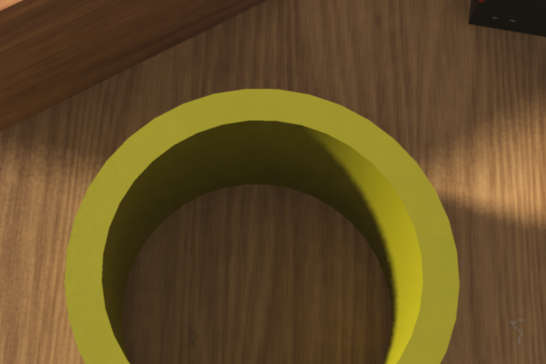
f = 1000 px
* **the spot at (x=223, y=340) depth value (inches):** 11
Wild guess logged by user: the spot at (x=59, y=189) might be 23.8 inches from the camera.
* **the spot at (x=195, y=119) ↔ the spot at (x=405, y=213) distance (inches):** 2.2
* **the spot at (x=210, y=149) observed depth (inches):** 10.3
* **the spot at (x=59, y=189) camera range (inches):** 11.5
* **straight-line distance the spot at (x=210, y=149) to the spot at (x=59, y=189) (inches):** 2.2
